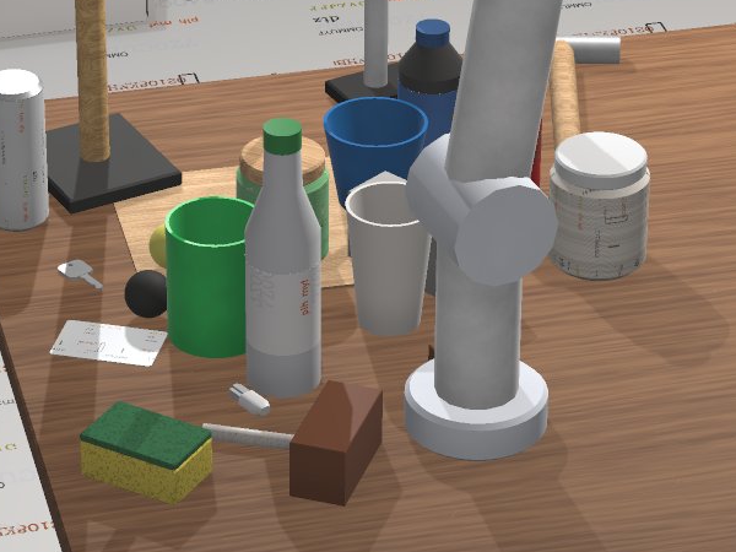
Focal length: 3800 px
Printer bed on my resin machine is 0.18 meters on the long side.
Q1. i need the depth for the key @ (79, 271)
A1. 3.2 meters.

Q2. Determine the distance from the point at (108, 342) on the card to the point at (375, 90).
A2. 0.46 meters.

